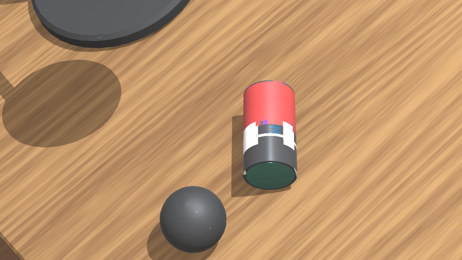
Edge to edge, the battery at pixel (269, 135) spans 3.2 centimetres.
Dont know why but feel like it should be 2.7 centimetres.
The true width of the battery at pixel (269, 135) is 3.2 centimetres.
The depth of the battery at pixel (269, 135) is 60 centimetres.
